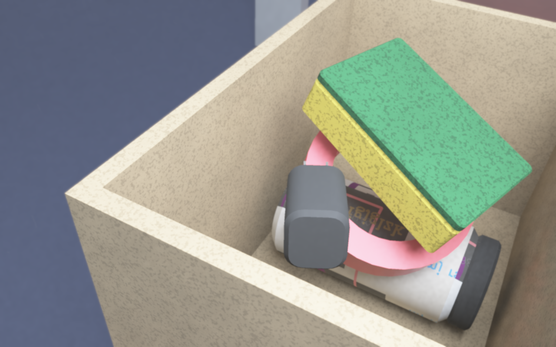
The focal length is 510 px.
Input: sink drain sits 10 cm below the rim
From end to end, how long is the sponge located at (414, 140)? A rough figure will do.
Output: about 11 cm
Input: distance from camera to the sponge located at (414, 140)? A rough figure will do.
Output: about 27 cm
